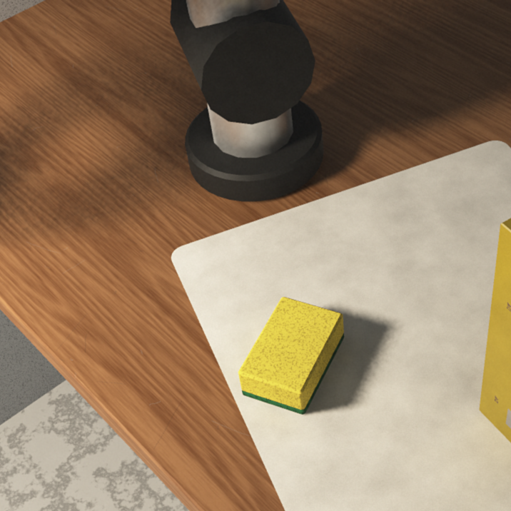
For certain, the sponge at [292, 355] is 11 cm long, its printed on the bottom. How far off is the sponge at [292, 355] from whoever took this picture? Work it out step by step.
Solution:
Actual size = 11.0 cm (as stated)
Opposite edges: (266, 402), (315, 306)
Apparent size = sqrt((315 - 266)^2 + (402 - 306)^2) = 108 px
Focal length: about 970 px
Distance = focal length * actual size / apparent size = 970 * 11.0 / 108 = 98.8 cm
